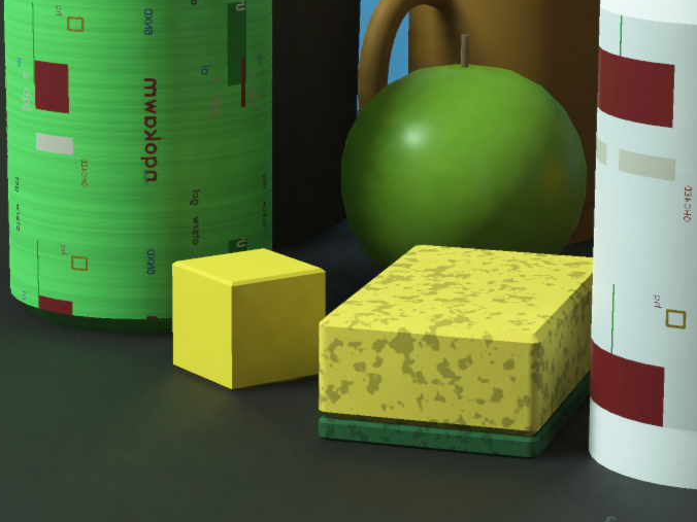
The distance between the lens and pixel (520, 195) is 0.86 m.
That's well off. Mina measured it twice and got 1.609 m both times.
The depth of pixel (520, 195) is 1.609 m.
